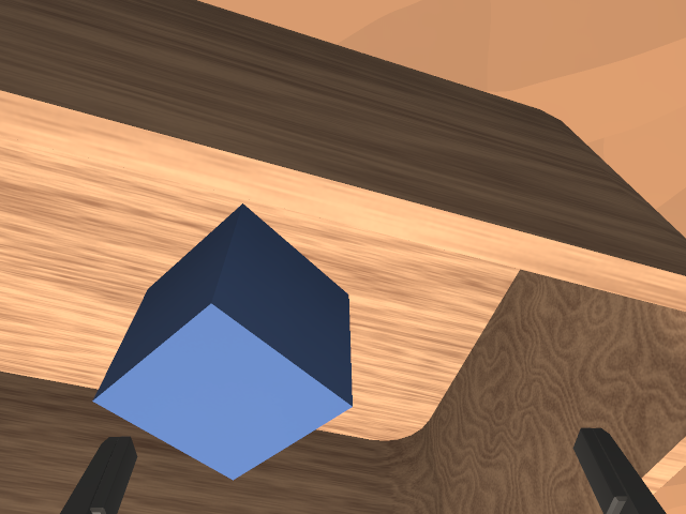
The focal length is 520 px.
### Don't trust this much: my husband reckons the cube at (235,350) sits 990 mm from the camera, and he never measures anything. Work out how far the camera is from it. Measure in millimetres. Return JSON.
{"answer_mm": 111}

